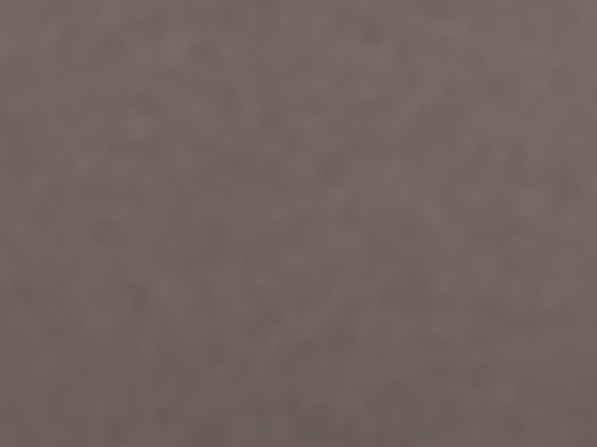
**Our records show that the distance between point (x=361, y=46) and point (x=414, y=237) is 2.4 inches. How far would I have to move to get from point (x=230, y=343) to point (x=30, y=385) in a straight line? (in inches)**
2.2 inches

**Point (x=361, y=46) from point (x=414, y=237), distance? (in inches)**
2.4 inches

